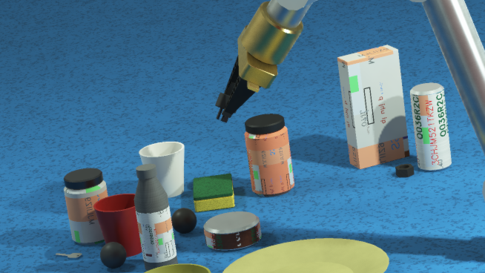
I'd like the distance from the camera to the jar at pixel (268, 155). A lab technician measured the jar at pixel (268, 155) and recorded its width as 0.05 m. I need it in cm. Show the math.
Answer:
True span ≈ 5.0 cm, as given
Edge pixels: (248, 157), (290, 152)
Apparent span = √((290 - 248)² + (157 - 152)²) = 42 px
Focal length ≈ 2110 px
Depth = focal length · true span / apparent span = 2110 · 5.0 / 42 = 251.2 cm
